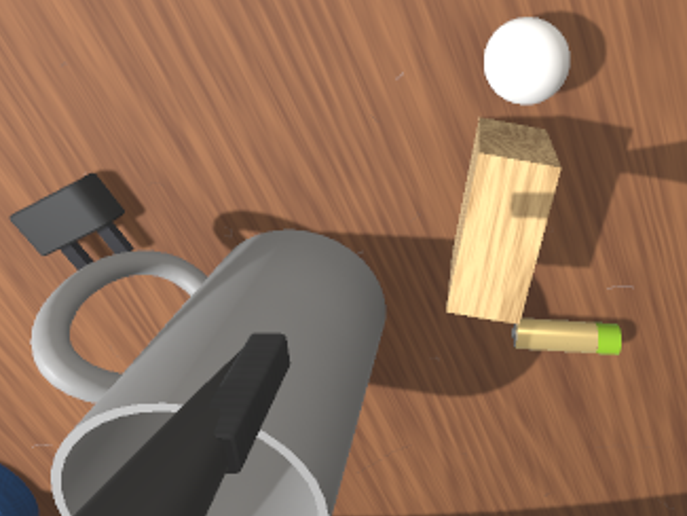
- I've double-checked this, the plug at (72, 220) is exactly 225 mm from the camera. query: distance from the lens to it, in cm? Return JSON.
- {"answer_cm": 22.5}
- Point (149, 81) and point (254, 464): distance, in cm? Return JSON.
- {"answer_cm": 14.5}
